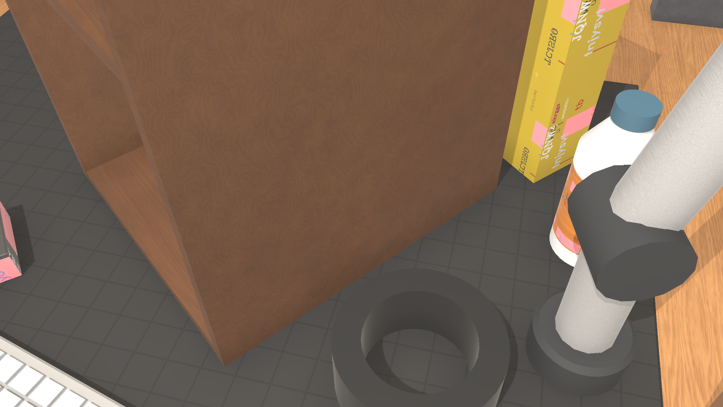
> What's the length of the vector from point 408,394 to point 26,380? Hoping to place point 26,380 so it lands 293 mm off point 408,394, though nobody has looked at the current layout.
Approx. 257 mm
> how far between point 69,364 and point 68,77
Approx. 228 mm
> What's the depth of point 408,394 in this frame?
Approx. 381 mm
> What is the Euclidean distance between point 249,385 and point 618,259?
Approx. 257 mm
